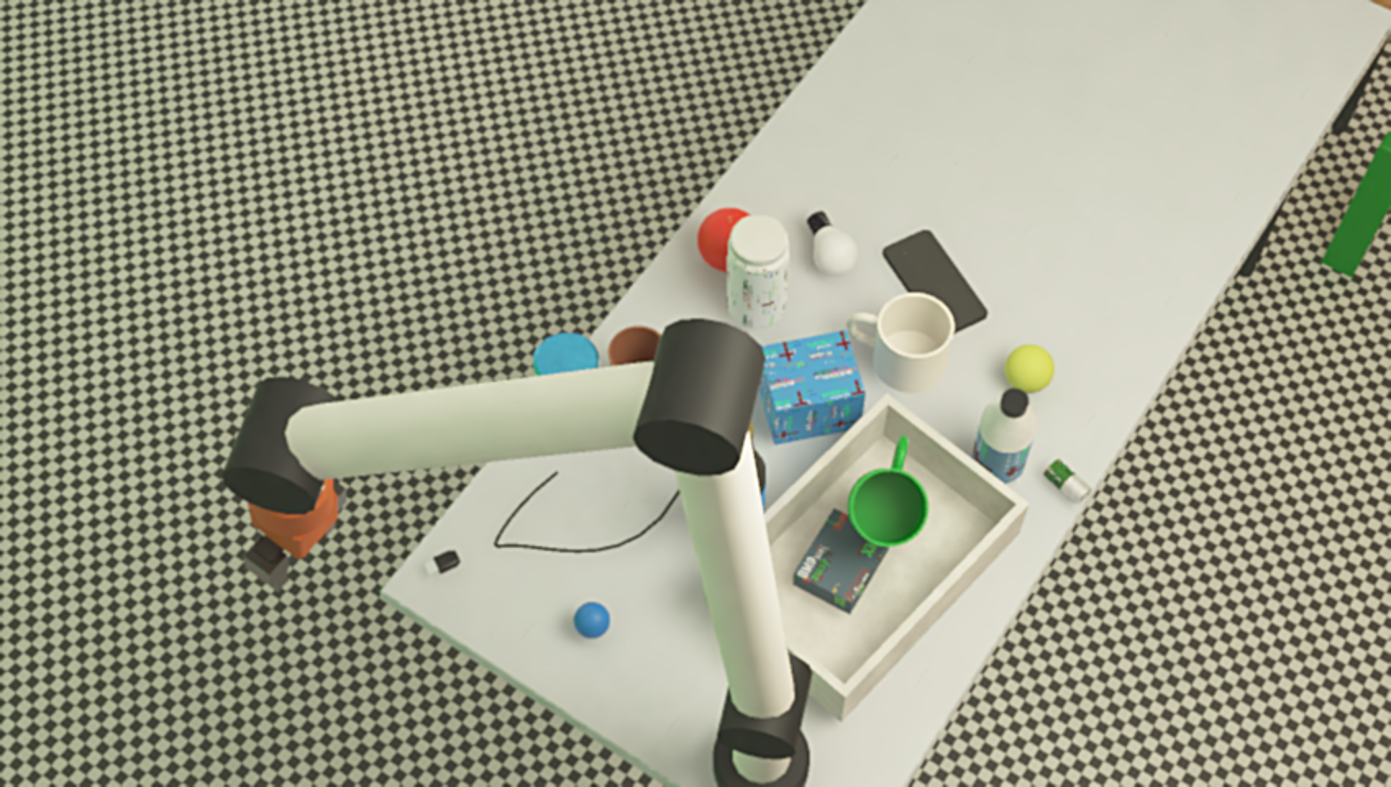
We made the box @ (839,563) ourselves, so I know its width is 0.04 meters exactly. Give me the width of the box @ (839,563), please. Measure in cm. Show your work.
Real size ≈ 4.0 cm (as stated)
Answer: 4.0 cm
